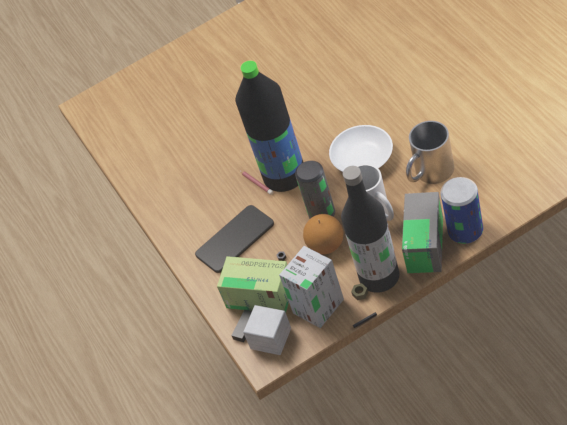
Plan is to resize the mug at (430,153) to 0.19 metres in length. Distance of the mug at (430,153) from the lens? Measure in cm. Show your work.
True size ≈ 12.0 cm
Opposite edges: (429, 183), (434, 121)
Size in pixels = √((434 - 429)² + (183 - 121)²) = 62 px
Focal length ≈ 1300 px
Distance from the camera = focal length · true size / size in pixels = 1300 · 12.0 / 62 = 251.6 cm
